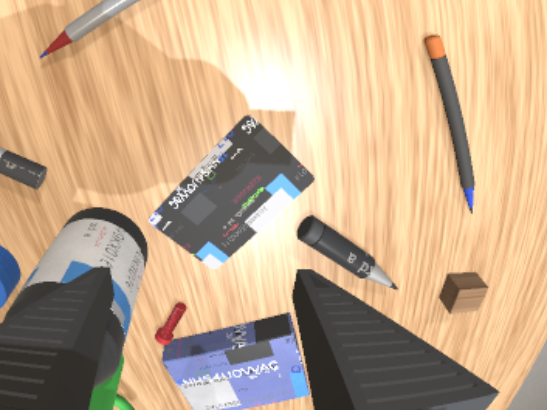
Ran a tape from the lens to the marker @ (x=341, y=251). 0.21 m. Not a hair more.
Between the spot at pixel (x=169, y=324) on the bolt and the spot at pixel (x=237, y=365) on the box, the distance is 0.055 m.
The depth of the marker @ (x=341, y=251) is 0.21 m.
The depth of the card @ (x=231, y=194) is 0.202 m.
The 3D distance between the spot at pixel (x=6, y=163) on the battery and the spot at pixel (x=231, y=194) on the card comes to 0.125 m.
